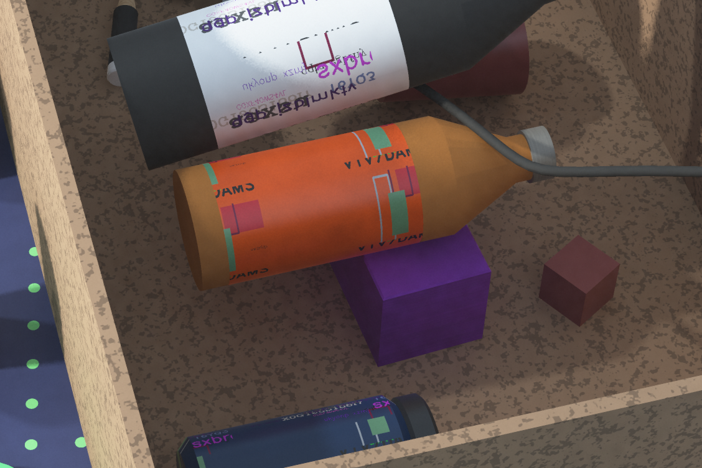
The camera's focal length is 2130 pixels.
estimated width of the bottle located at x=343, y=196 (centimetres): 6.6
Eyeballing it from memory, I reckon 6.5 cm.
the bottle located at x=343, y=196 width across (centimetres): 6.6
